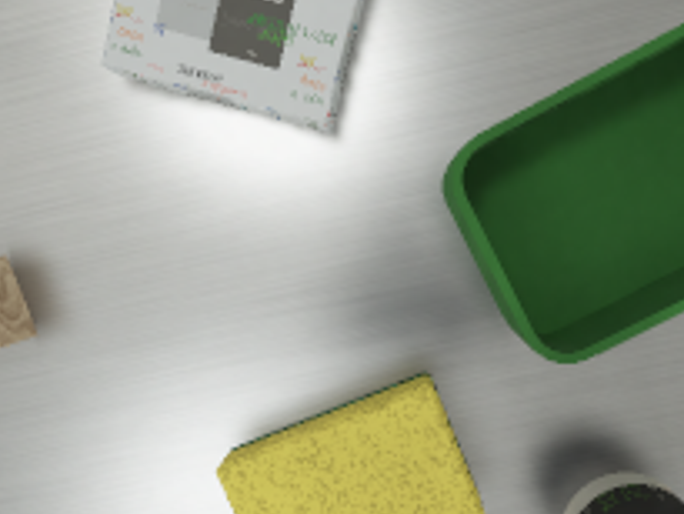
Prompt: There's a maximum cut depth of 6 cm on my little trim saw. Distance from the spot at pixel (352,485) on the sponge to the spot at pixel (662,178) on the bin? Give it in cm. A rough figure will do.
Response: I'd say 17 cm.

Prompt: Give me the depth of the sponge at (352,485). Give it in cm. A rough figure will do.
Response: I'd estimate 30 cm.

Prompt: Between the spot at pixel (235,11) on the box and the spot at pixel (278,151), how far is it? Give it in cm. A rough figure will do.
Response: Looks like 5 cm.

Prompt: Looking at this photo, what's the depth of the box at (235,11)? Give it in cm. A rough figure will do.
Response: Approximately 30 cm.

